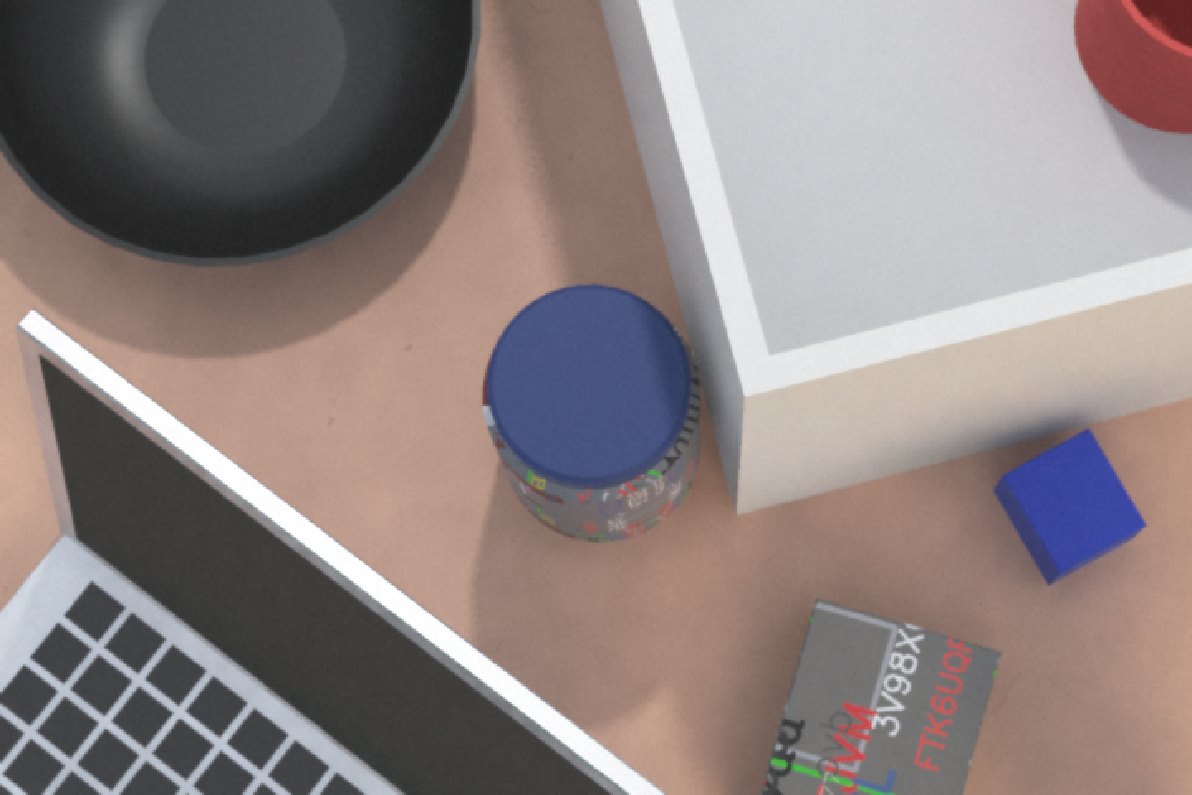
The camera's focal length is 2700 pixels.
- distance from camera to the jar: 883 mm
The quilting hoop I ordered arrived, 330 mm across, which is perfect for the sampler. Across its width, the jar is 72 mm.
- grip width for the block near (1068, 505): 40 mm
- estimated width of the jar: 72 mm
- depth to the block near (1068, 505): 961 mm
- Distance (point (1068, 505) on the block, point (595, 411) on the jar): 187 mm
